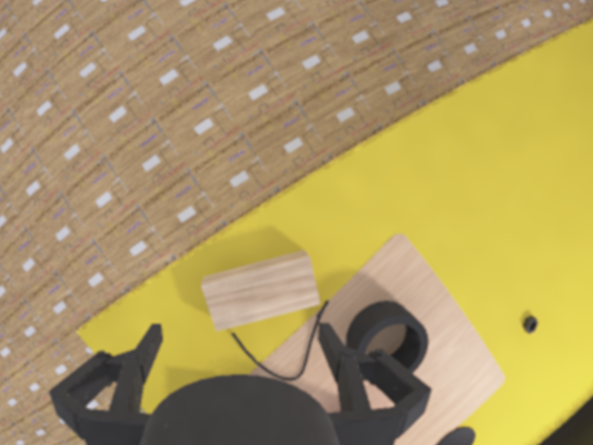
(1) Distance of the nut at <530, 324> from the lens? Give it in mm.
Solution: 483 mm
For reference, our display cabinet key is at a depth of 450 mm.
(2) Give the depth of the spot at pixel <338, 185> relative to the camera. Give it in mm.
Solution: 412 mm
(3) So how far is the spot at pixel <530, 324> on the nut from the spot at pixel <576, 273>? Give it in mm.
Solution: 146 mm
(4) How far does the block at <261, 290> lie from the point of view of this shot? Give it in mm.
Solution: 385 mm
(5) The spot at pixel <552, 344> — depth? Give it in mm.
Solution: 520 mm
